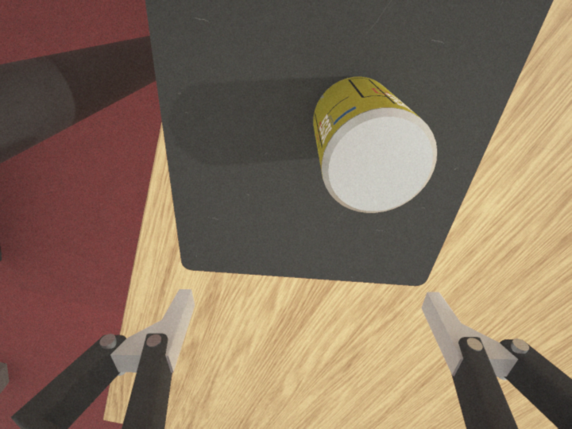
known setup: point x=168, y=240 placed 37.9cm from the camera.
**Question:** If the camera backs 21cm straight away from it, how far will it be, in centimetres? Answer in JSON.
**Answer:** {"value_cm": 58.9}

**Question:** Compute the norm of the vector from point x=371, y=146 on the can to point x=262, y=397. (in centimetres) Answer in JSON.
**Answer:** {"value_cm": 54.4}

